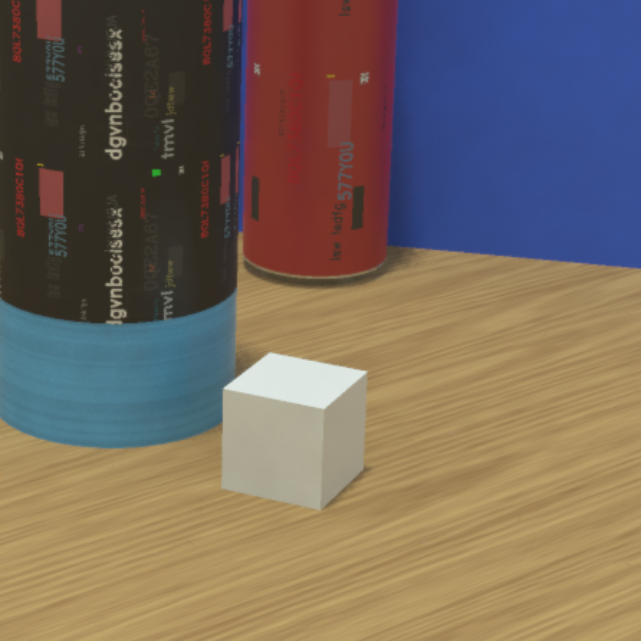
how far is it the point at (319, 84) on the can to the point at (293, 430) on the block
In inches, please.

7.4 in

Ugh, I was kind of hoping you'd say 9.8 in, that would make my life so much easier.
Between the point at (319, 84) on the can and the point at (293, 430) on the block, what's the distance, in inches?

7.4 in

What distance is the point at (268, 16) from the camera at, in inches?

31 in

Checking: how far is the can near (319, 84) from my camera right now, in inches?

31 in

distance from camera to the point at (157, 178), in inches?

25.7 in

